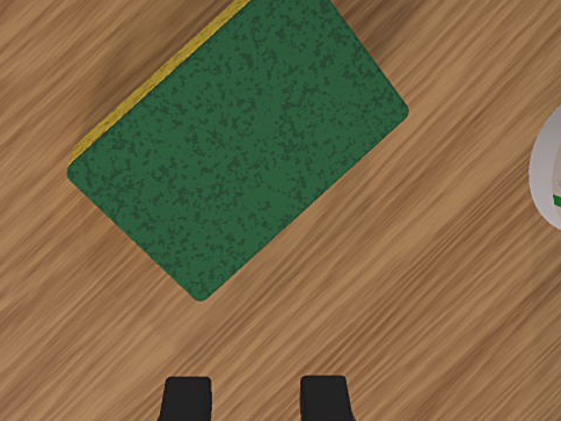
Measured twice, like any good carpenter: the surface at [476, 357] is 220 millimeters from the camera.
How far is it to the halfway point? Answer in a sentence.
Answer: It works out to 110 millimeters.
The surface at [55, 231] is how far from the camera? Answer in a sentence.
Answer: The z-distance from the camera to the surface at [55, 231] is 168 millimeters.
